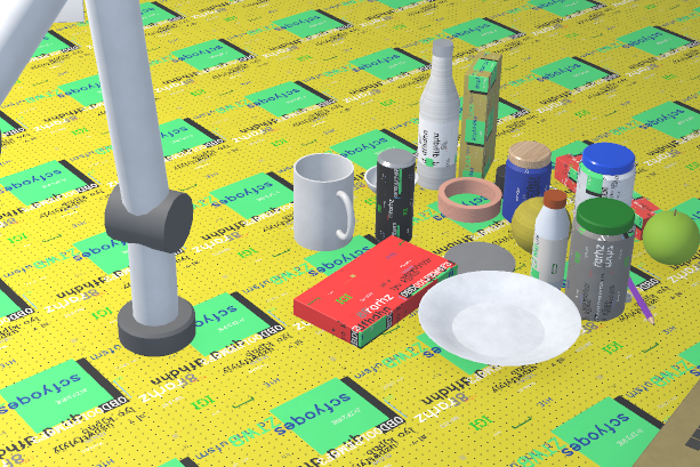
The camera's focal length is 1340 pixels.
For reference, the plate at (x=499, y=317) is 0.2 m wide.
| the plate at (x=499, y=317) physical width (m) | 0.2 |
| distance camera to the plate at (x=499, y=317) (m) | 1.7 |
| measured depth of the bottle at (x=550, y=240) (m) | 1.7 |
